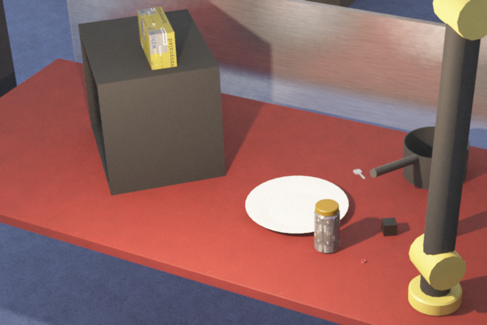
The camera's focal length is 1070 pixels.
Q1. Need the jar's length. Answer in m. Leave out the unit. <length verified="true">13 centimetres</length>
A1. 0.13

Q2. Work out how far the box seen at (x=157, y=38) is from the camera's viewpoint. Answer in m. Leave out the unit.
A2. 2.63

